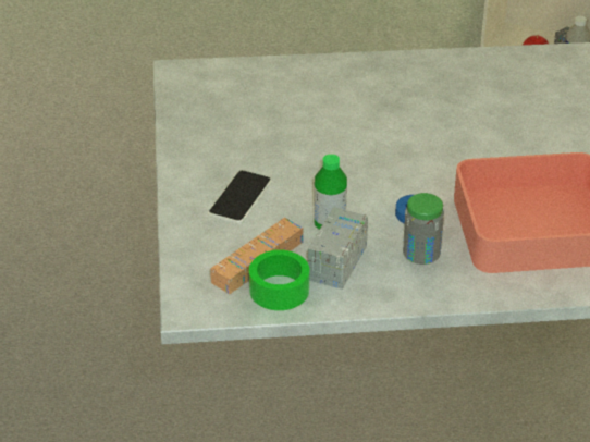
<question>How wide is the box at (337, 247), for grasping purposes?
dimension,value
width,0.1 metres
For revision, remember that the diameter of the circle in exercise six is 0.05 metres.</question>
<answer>The width across the box at (337, 247) works out to 0.1 metres.</answer>
